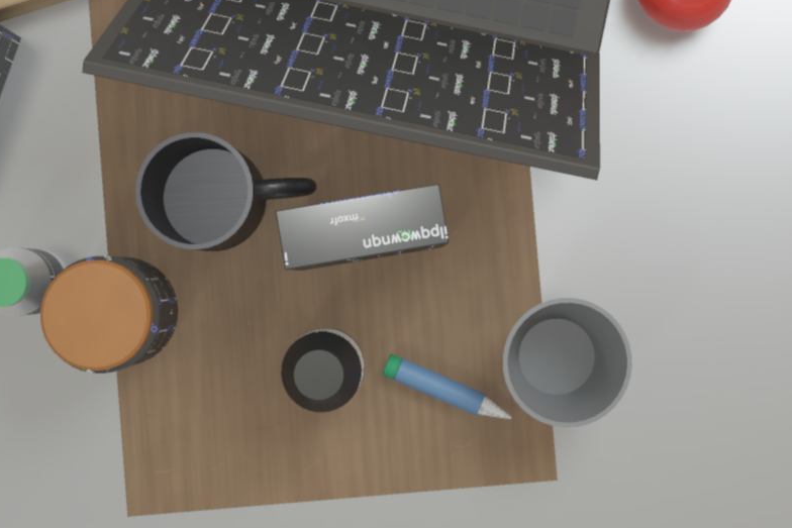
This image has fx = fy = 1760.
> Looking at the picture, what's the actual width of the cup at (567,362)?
Maybe 8 centimeters.
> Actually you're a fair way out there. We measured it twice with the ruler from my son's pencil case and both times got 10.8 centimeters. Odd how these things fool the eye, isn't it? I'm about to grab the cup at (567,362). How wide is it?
The answer is 10.8 centimeters.
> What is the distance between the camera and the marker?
The camera is 156.5 centimeters from the marker.
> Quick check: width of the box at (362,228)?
4.8 centimeters wide.
